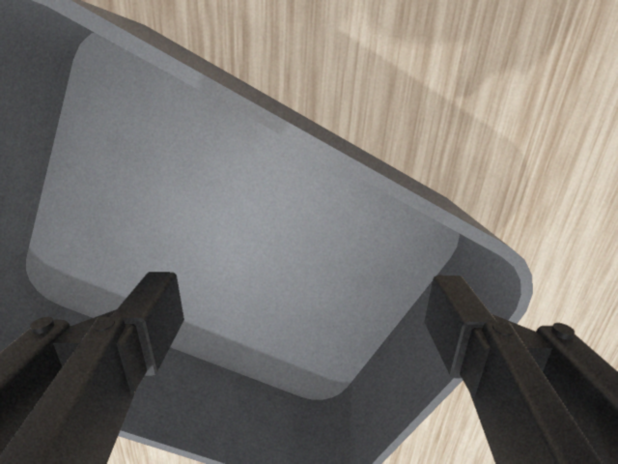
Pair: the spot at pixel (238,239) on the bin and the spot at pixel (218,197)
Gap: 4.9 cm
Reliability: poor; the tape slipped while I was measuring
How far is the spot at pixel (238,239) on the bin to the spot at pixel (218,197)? approximately 3.3 cm
